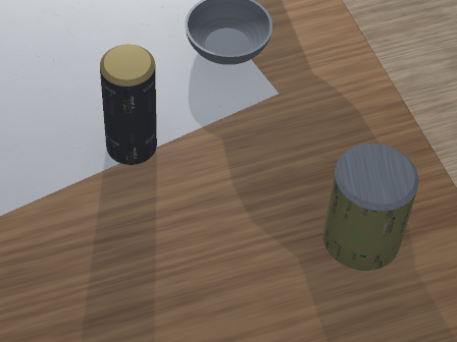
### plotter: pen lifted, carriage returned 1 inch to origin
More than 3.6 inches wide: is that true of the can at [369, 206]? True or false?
False.

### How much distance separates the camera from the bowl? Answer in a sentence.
The camera is separated from the bowl by 47.7 inches.

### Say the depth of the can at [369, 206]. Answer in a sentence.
Seen from the camera, the can at [369, 206] lies at a depth of 36.5 inches.

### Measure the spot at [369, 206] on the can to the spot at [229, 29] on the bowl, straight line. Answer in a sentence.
The Euclidean distance from the spot at [369, 206] on the can to the spot at [229, 29] on the bowl measures 13.7 inches.

